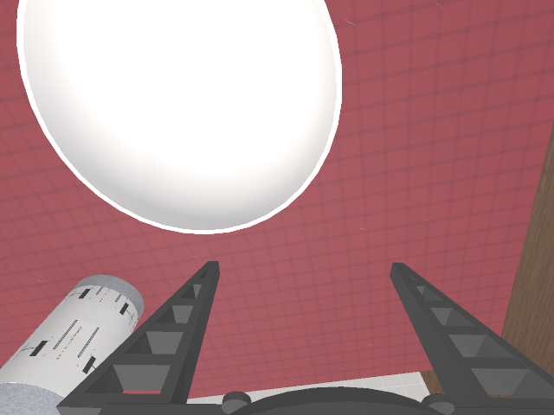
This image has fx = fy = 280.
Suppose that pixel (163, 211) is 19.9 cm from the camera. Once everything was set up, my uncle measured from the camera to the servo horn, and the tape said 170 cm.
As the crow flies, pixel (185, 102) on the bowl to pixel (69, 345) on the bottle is 19.9 cm.
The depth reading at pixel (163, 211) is 19.9 cm.
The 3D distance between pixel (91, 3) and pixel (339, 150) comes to 17.8 cm.
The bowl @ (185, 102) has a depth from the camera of 19.8 cm.
